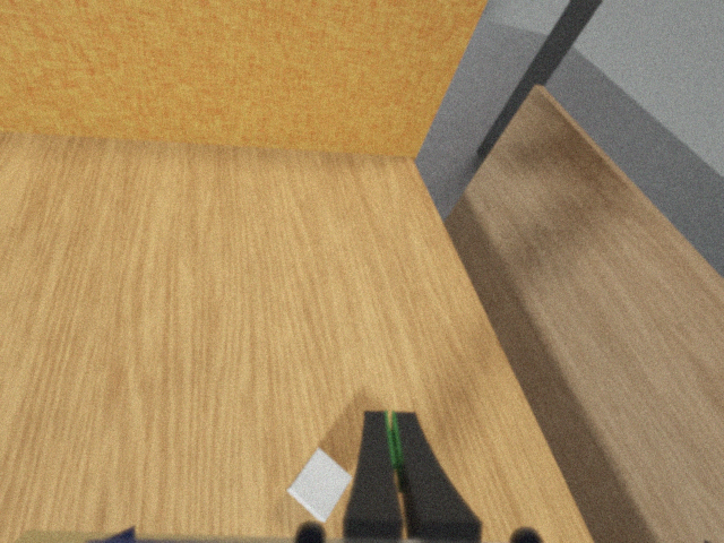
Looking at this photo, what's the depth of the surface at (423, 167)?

Approx. 207.9 centimeters

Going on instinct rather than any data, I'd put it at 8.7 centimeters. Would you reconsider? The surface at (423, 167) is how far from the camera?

Approx. 207.9 centimeters

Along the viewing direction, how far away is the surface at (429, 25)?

Approx. 49.5 centimeters

